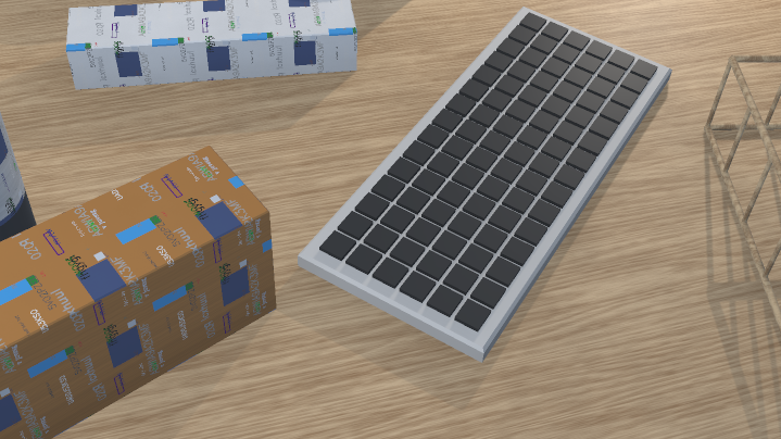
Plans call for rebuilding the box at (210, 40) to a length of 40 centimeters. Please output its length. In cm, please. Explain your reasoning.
Distance from the camera ≈ 71.6 cm
Endpoints: (66, 49), (355, 29)
Span in the image = √((355 - 66)² + (49 - 29)²) = 290 px
Focal length ≈ 1030 px
Real span = distance from the camera × span in the image / focal length = 71.6 × 290 / 1030 = 20.2 cm
